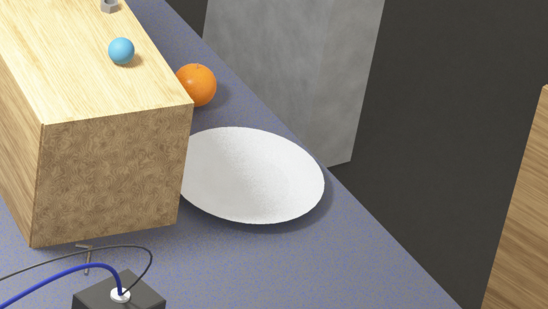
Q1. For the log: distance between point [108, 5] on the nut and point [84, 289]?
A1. 0.47m

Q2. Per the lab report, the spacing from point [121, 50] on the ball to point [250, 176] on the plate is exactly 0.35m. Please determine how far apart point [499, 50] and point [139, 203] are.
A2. 2.37m

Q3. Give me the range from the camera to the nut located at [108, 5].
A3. 3.15m

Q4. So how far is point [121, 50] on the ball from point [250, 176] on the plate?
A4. 0.35m

